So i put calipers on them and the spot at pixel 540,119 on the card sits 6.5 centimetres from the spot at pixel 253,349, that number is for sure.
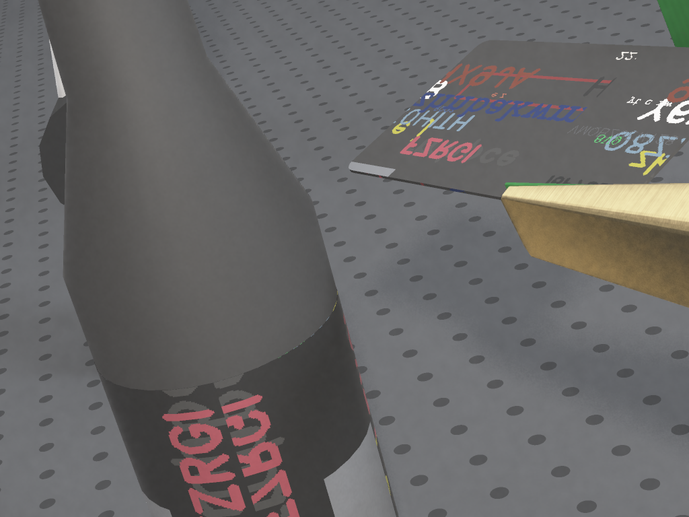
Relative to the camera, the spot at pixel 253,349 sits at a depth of 21.8 centimetres.
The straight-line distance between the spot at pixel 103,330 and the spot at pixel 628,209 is 9.6 centimetres.
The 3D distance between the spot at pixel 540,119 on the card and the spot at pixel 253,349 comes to 6.5 centimetres.
